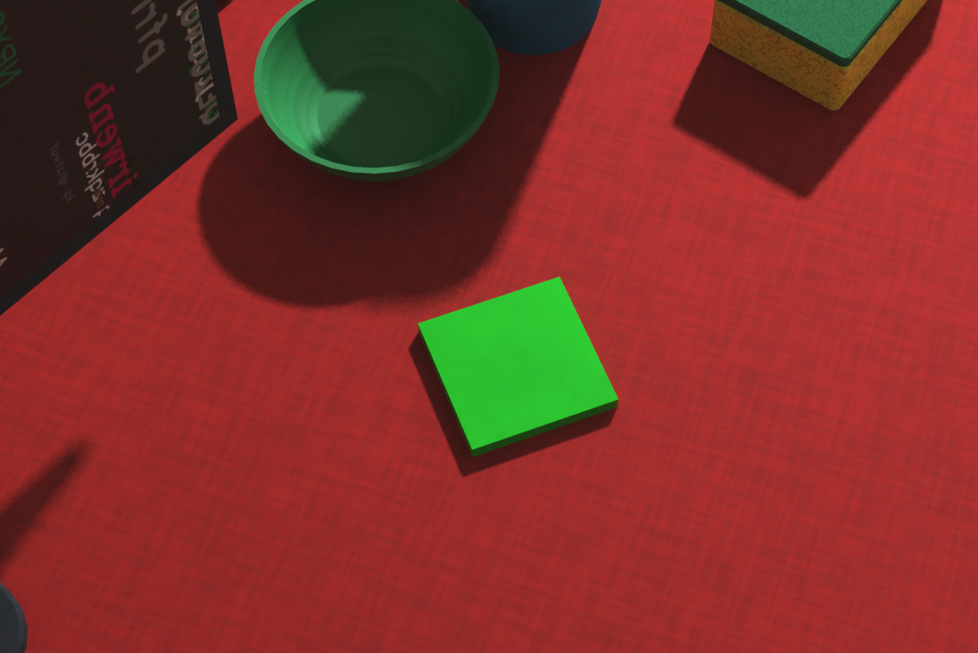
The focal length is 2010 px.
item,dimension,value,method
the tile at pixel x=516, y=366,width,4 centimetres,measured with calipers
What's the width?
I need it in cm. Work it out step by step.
Real span = 4.0 cm, as given
There's nothing to calculate: the width is 4.0 cm.
